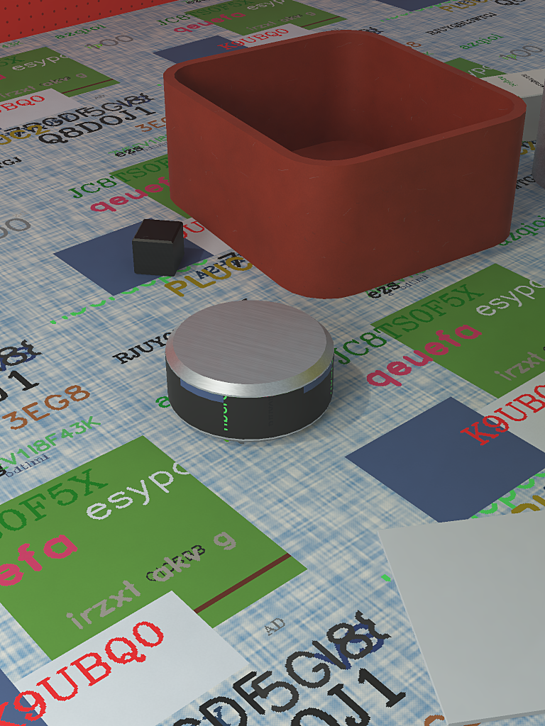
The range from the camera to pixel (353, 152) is 83.3 cm.
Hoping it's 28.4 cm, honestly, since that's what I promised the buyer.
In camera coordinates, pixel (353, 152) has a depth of 83.3 cm.
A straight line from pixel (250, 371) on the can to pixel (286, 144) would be 33.1 cm long.
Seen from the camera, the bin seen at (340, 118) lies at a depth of 84 cm.
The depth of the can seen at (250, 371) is 54.3 cm.
